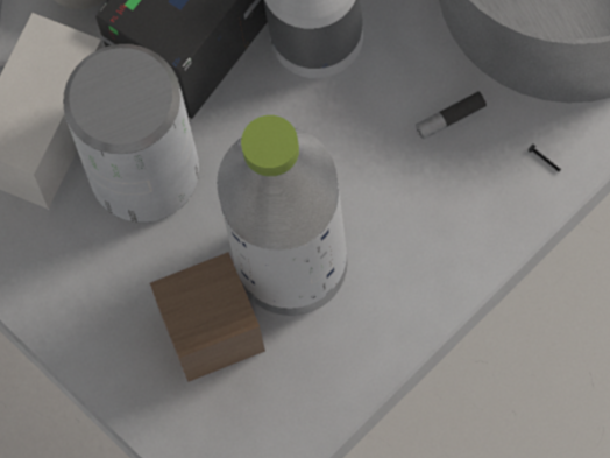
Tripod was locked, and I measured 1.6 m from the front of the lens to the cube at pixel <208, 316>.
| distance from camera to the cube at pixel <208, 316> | 1.6 m |
